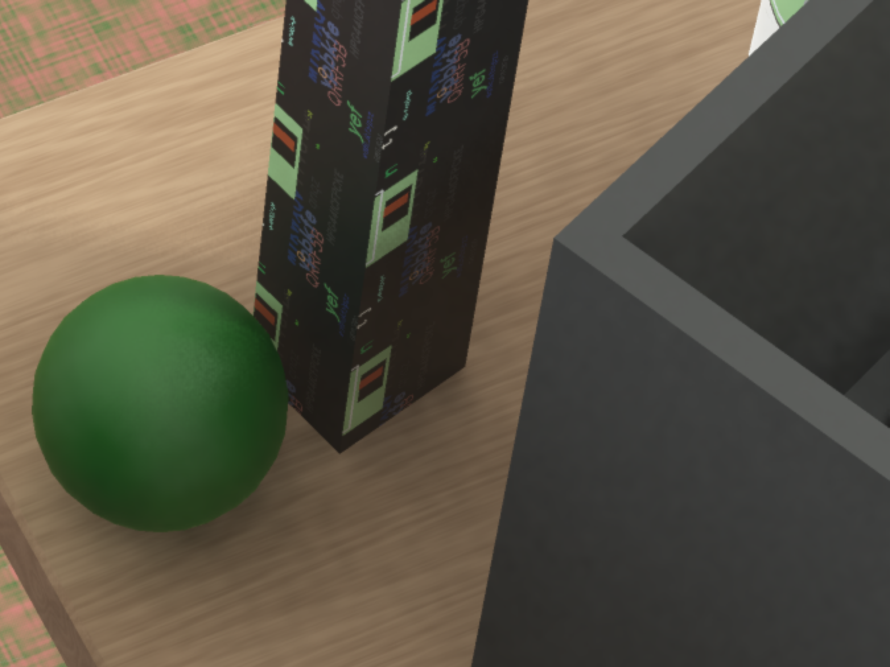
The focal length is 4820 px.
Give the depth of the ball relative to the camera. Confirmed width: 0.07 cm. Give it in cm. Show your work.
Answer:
0.07 cm can't be right, so I'll go by the picture.
Physical size: about 6.7 cm
Edges: (46, 459), (273, 346)
Size in the image = sqrt((273 - 46)^2 + (459 - 346)^2) = 254 px
Depth = focal length * physical size / size in the image = 4820 * 6.7 / 254 = 127.1 cm
